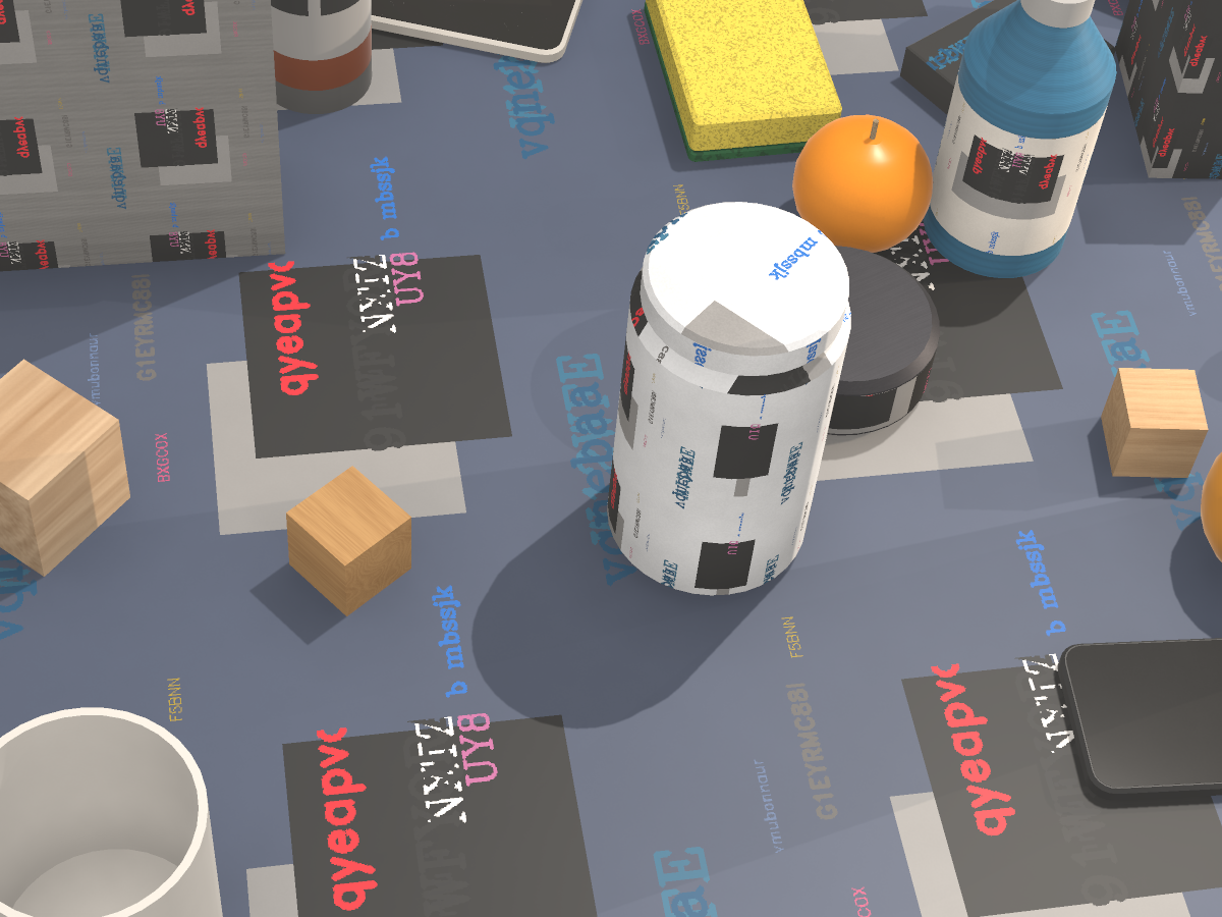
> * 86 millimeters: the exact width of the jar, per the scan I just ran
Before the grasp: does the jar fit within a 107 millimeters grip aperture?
yep
